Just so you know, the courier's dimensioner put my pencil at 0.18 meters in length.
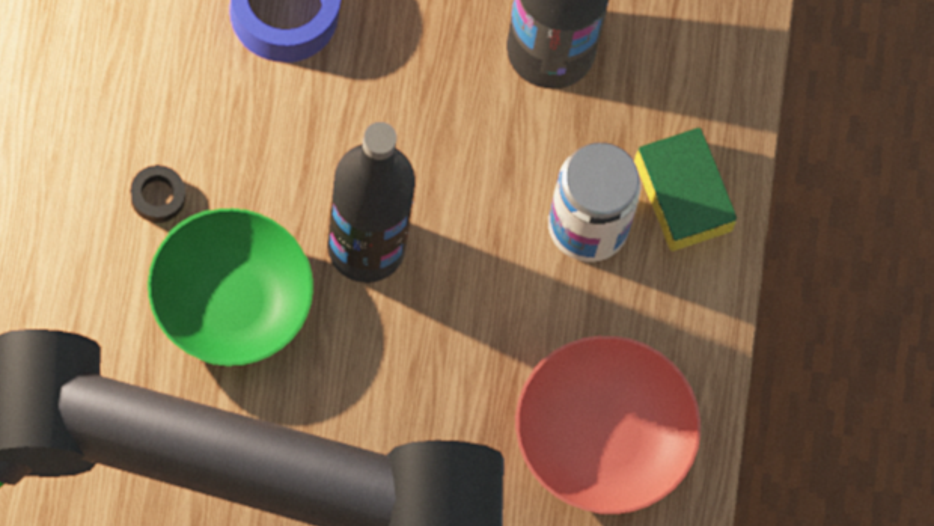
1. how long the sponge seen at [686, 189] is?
0.11 meters
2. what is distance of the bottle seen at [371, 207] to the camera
4.12 meters
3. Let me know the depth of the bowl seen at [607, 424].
4.27 meters
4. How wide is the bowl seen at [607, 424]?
0.17 meters
